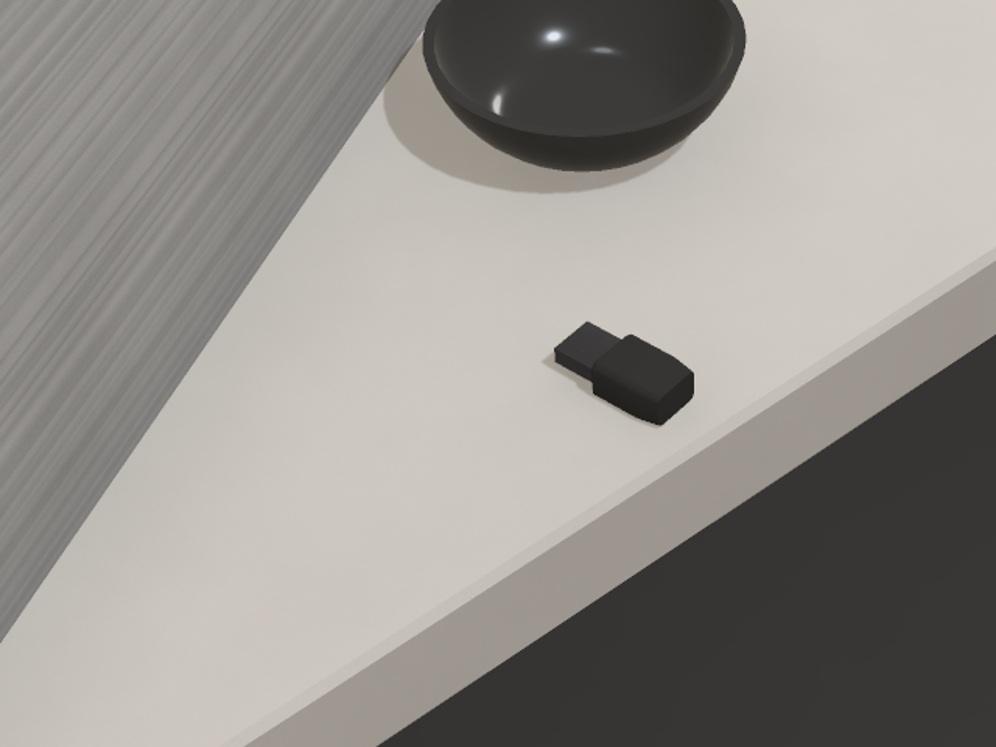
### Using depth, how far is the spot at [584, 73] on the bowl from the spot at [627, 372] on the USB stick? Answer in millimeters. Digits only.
121

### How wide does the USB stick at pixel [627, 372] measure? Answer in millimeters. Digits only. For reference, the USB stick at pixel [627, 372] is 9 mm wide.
9

